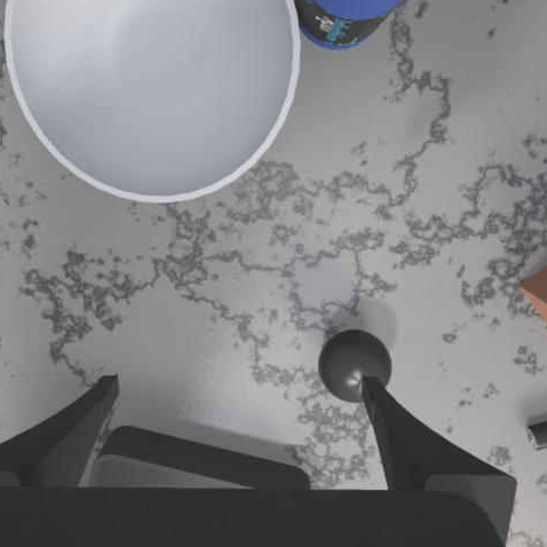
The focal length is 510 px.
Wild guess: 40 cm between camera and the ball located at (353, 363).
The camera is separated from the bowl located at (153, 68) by 25.8 cm.
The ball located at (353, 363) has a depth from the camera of 26.3 cm.
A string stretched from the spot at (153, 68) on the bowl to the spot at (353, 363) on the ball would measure 18 cm.
